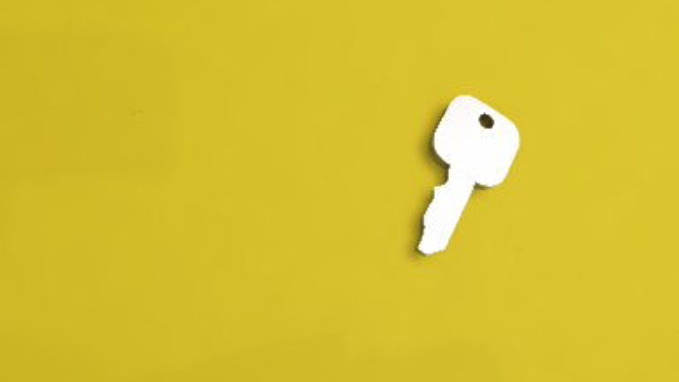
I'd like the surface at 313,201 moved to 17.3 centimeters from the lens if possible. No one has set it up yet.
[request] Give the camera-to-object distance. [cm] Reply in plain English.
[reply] Along the camera's viewing axis, the surface at 313,201 is 15 centimeters out.
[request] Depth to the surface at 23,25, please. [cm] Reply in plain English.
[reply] The depth of the surface at 23,25 is 14.4 centimeters.
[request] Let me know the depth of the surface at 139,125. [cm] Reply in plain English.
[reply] Relative to the camera, the surface at 139,125 sits at a depth of 14.5 centimeters.
